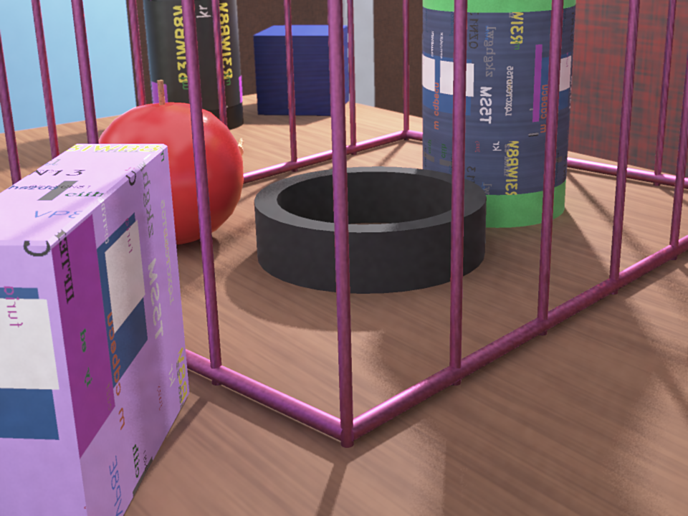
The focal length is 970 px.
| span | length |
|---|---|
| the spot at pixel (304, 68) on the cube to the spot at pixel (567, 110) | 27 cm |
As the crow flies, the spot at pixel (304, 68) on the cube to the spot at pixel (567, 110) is 27 cm.
